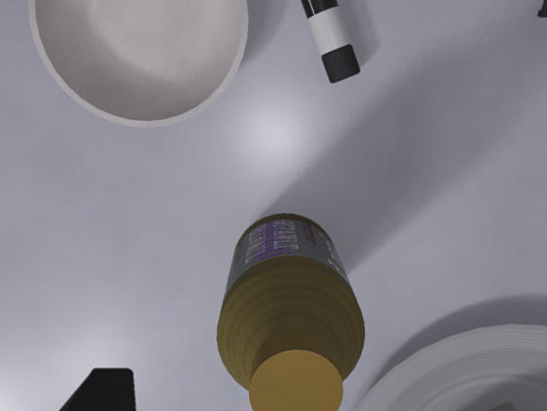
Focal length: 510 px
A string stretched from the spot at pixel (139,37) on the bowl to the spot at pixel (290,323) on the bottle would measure 0.16 meters.
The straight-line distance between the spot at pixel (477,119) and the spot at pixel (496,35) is 0.04 meters.
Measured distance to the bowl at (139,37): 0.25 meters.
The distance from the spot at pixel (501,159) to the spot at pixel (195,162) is 0.16 meters.
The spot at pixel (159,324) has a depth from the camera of 0.29 meters.
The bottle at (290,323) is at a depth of 0.17 meters.
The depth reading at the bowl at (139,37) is 0.25 meters.
